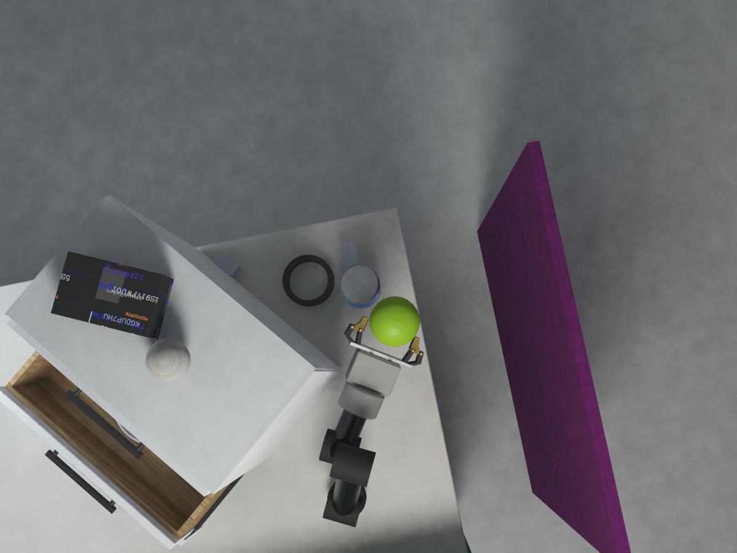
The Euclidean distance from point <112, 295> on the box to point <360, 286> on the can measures 59.1cm.
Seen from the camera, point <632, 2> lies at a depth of 248.8cm.
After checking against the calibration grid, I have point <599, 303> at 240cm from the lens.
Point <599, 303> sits 240cm from the camera.
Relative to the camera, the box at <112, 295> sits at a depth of 115cm.
